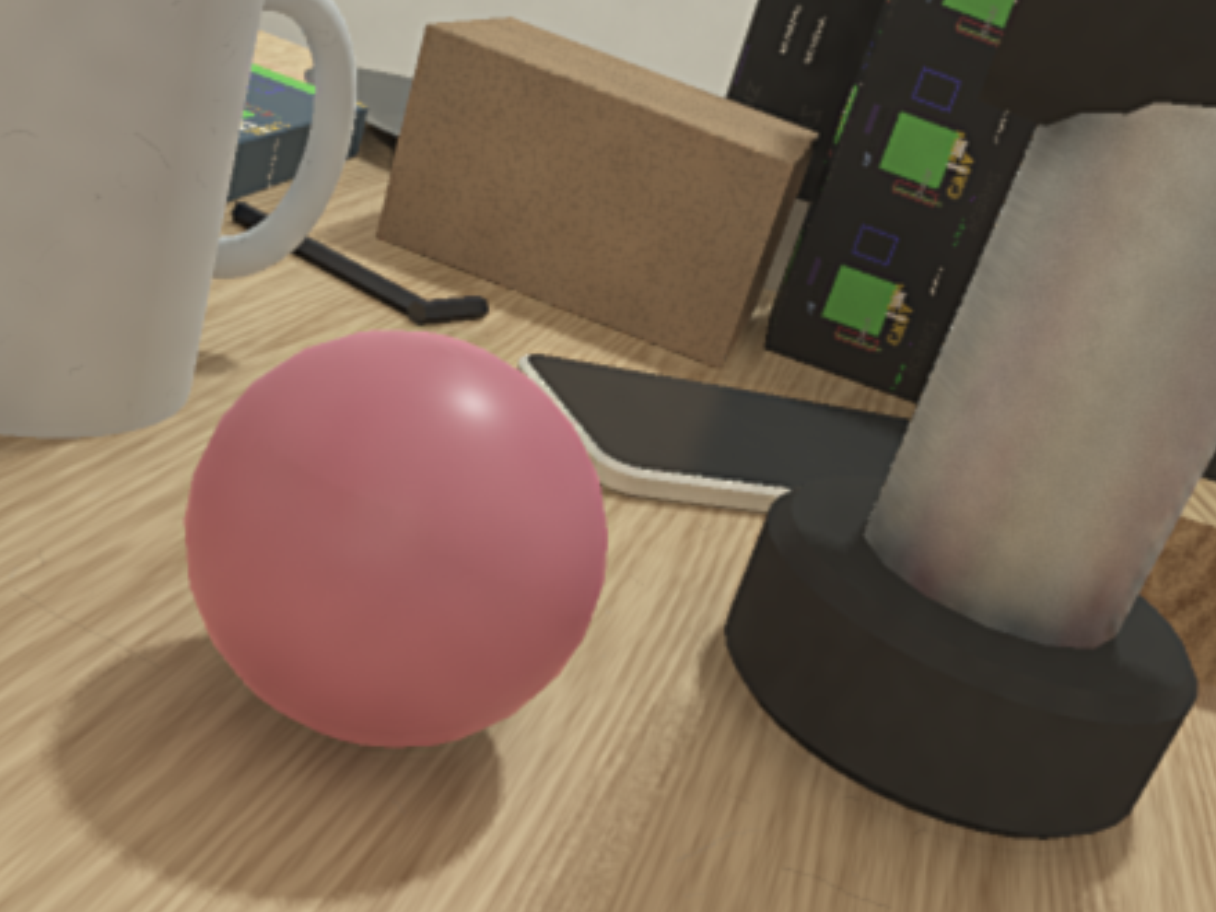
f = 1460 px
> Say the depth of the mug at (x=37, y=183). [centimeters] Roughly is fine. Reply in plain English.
About 27 centimeters.
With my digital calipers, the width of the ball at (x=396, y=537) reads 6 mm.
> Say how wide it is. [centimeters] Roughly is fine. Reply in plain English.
Roughly 6 centimeters. The 6 mm figure must have the wrong number or unit.
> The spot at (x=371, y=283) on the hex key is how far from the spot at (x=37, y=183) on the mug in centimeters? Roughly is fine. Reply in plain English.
That's roughly 18 centimeters.
